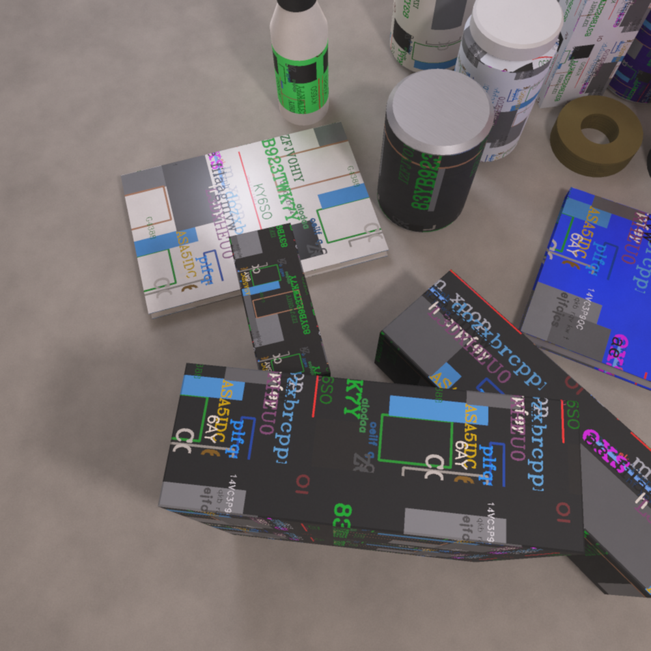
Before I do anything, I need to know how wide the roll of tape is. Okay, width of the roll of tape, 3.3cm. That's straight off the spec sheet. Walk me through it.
Physical size = 3.3 cm (given)
Answer: 3.3 cm
